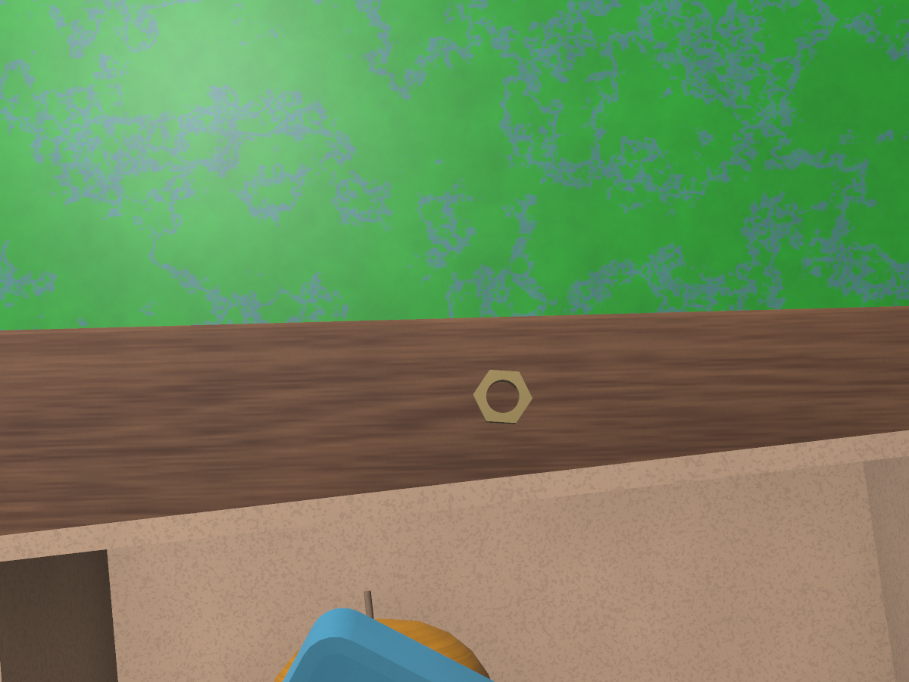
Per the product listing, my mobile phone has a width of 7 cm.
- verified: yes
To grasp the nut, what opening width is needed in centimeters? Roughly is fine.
2 cm
